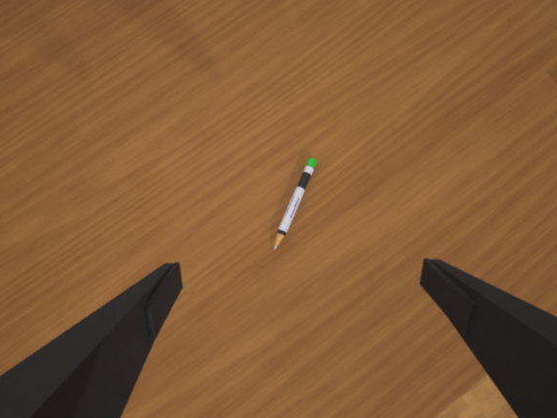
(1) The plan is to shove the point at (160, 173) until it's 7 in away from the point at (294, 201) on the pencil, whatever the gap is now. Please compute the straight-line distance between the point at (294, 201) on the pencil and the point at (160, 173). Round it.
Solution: 5 in
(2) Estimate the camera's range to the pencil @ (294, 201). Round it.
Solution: 10 in
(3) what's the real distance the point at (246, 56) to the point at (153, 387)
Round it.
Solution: 12 in
